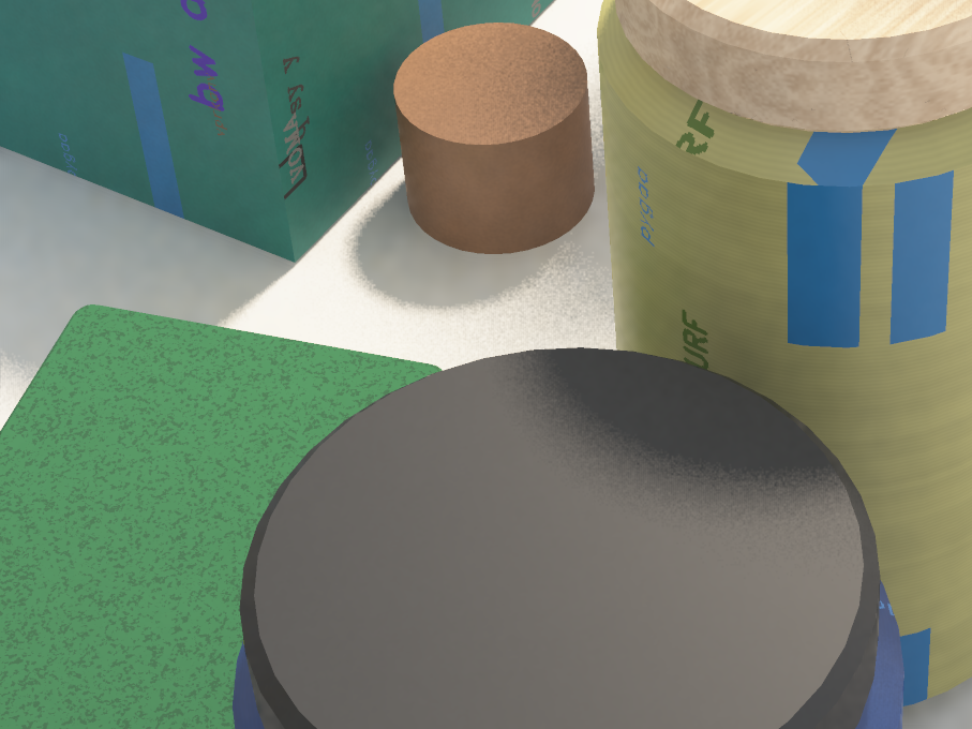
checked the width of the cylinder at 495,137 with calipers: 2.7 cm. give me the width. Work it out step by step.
Physical size = 2.7 cm (given)
Answer: 2.7 cm
